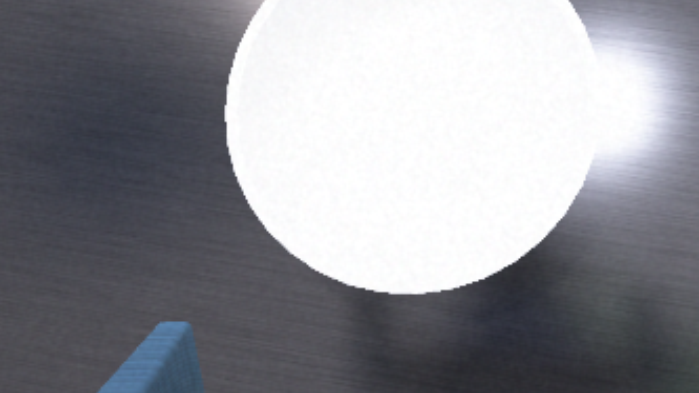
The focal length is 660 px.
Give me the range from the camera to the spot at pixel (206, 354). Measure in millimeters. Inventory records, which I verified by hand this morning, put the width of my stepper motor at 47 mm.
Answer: The spot at pixel (206, 354) has a depth from the camera of 184 mm.
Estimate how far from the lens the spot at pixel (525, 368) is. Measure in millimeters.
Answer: The depth at the spot at pixel (525, 368) is 163 mm.
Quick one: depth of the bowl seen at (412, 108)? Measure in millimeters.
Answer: The distance between the lens and the bowl seen at (412, 108) is 172 mm.
